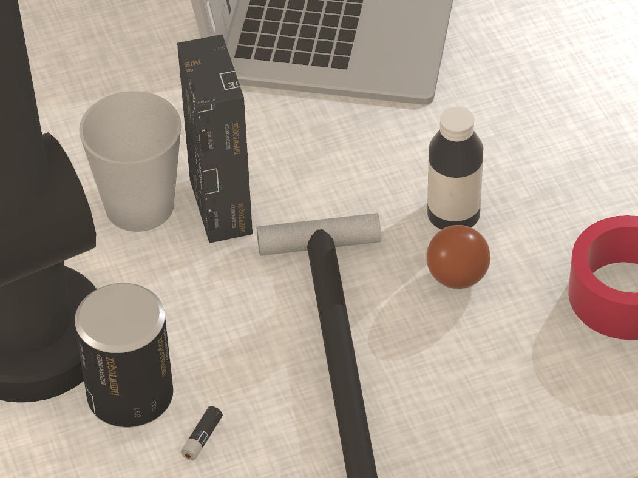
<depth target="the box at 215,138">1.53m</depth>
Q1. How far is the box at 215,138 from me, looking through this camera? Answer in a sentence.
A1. The distance between the lens and the box at 215,138 is 1.53m.

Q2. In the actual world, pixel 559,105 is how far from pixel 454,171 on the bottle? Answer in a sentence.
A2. The direct distance between pixel 454,171 on the bottle and pixel 559,105 works out to 0.16m.

